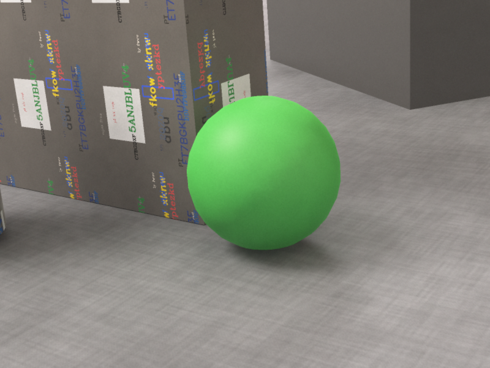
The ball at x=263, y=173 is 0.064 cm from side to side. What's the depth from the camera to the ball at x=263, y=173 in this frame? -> 0.306 meters
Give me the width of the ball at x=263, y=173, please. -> That 0.064 cm doesn't fit this picture. I'd estimate 0.064 meters.
